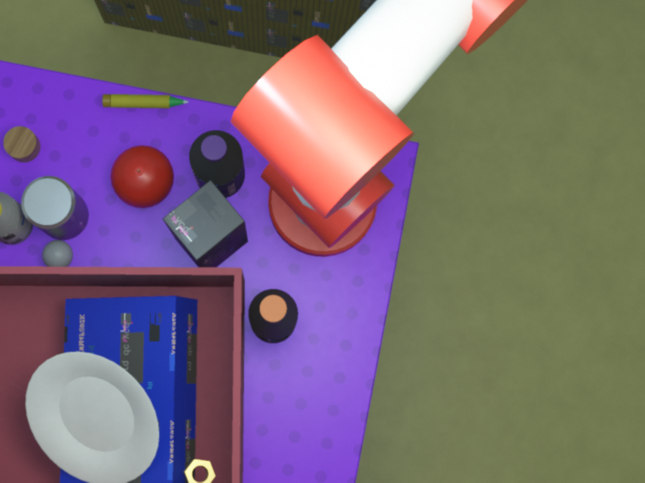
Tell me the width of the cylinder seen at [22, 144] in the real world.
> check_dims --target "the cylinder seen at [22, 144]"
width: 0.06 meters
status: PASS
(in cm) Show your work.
Real span ≈ 6.0 cm (as stated)
So the width is 6.0 cm.
